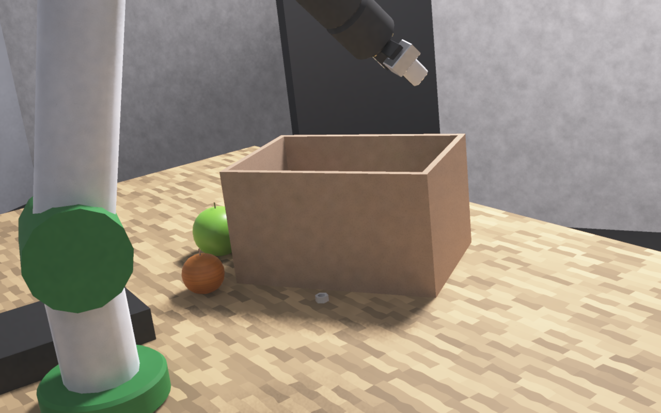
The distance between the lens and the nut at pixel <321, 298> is 1.107 m.
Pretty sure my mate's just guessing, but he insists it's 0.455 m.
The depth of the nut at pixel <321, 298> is 1.107 m.
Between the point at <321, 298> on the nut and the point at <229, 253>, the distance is 0.262 m.
